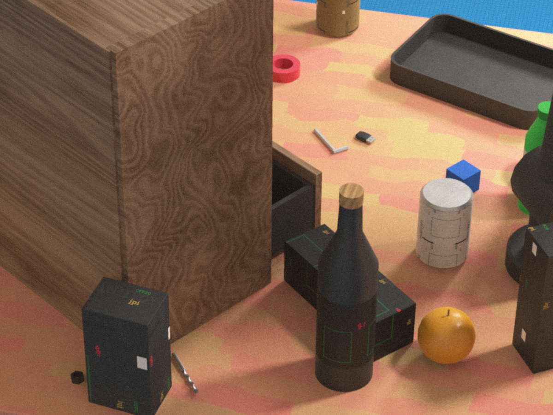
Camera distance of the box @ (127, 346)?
approximately 224 cm
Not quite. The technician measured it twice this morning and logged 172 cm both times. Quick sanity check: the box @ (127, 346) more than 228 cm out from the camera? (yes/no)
no
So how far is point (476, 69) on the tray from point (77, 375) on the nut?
approximately 71 cm
